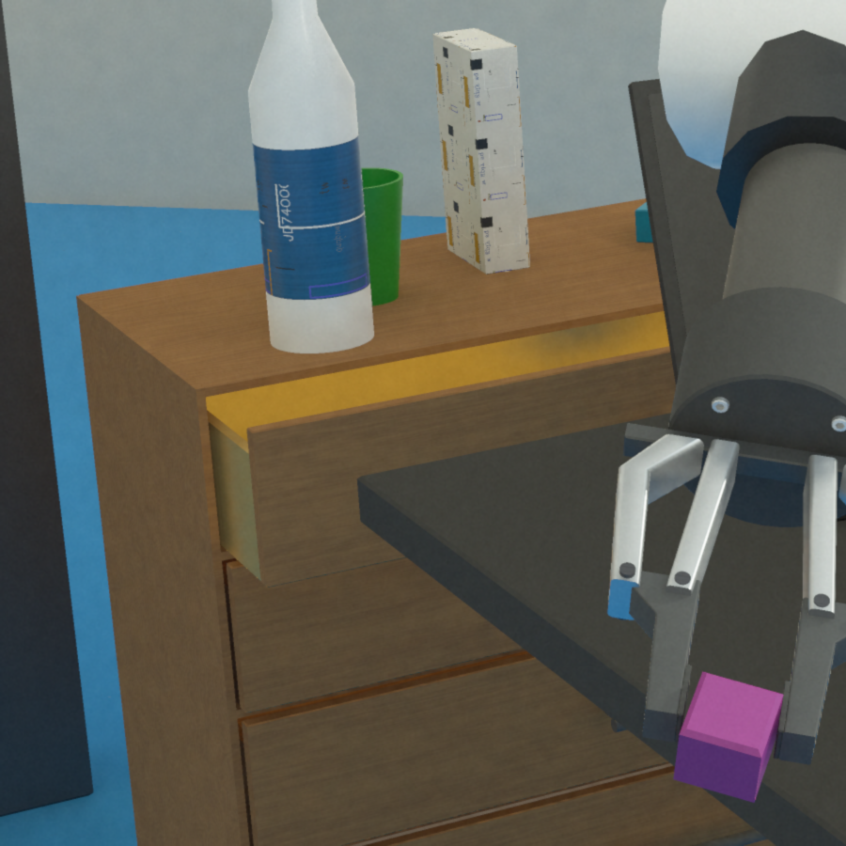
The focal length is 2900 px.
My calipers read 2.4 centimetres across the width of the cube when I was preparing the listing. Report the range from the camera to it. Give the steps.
Real span = 2.4 cm (as stated)
Opposite edges: (683, 724), (772, 749)
Span in pixels = sqrt((772 - 683)^2 + (749 - 724)^2) = 92 px
Depth = focal length * real span / span in pixels = 2900 * 2.4 / 92 = 75.7 cm
